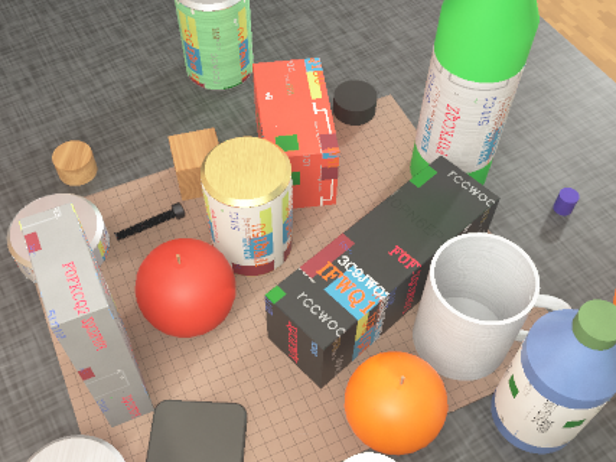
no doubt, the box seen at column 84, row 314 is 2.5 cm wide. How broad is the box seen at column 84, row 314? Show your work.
True span ~ 2.5 cm (from the question)
No estimate is needed, so the answer is 2.5 cm.
